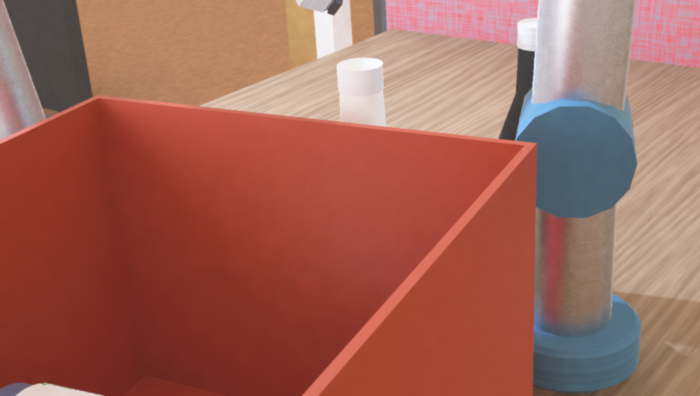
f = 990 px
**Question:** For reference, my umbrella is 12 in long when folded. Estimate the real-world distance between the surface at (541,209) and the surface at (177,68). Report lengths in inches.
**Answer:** approximately 129.2 in

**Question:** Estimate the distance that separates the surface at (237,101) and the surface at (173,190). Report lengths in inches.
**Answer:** approximately 27.7 in

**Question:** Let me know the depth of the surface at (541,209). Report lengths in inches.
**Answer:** approximately 26.2 in

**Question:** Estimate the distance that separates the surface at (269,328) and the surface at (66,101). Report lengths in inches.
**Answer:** approximately 112.5 in

